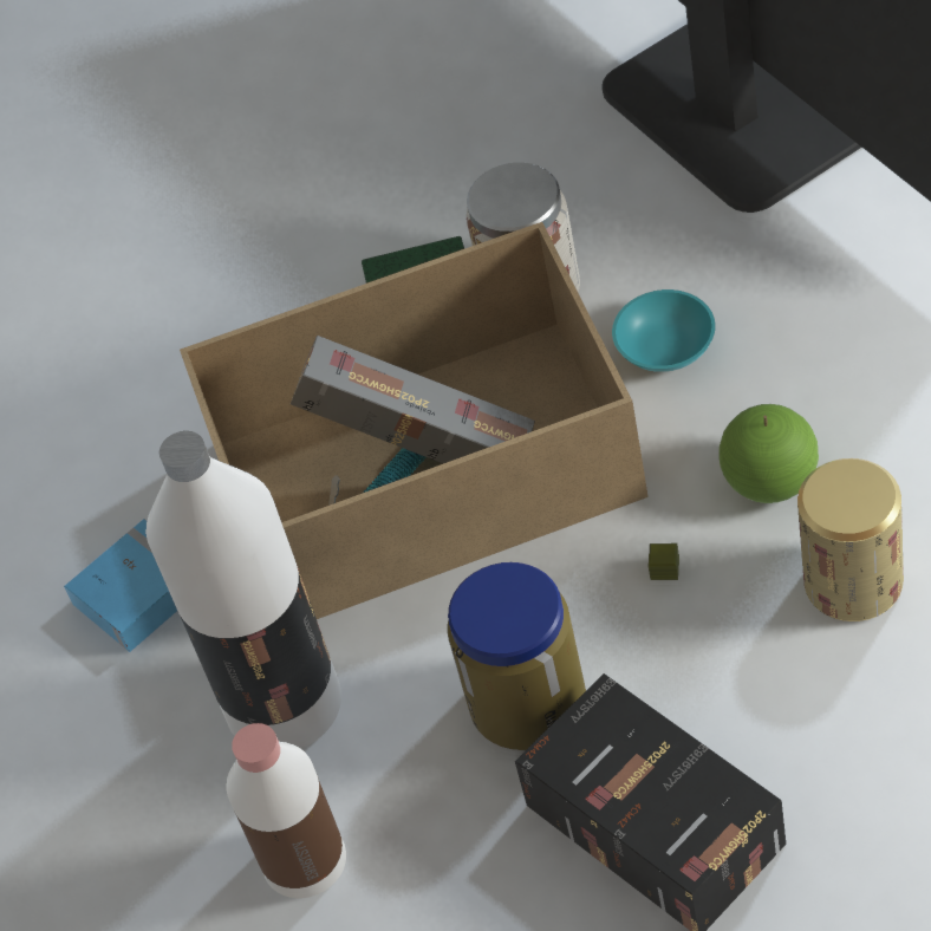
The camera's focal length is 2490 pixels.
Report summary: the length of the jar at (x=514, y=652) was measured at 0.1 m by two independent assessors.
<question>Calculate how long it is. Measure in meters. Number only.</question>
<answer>0.1</answer>
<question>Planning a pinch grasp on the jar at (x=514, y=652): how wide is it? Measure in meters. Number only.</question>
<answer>0.07</answer>
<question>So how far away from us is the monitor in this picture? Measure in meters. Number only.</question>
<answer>1.57</answer>
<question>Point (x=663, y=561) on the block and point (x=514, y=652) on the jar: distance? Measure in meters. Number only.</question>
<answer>0.15</answer>
